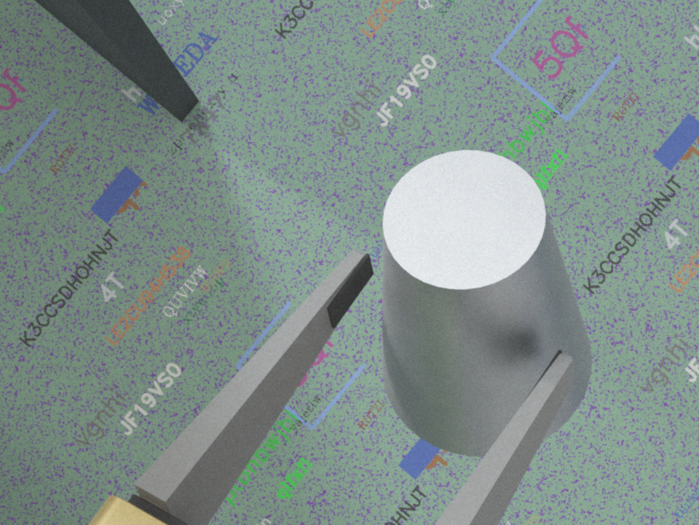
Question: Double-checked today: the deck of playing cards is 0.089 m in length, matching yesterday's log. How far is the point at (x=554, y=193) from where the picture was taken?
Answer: Approximately 1.694 m.

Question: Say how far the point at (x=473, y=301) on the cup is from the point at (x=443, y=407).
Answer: Approximately 0.064 m.

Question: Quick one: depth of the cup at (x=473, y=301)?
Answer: Approximately 0.749 m.

